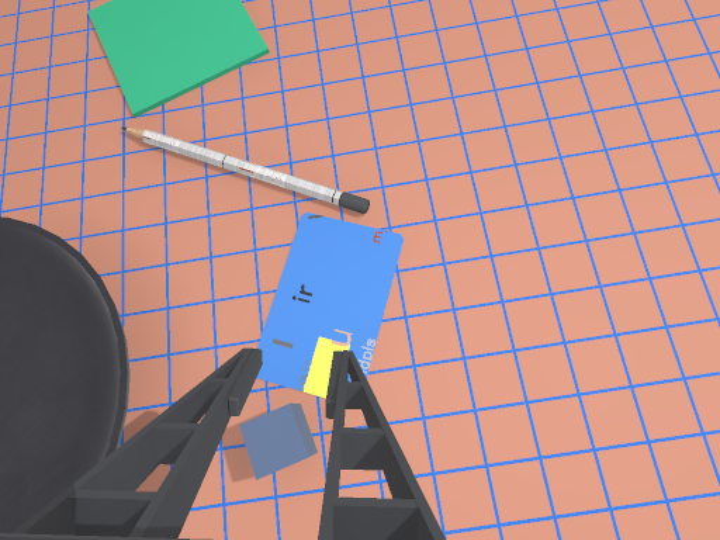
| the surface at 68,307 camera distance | 8.9 inches. |
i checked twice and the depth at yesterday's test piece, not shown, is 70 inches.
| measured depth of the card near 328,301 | 8.9 inches. |
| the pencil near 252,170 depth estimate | 9.5 inches. |
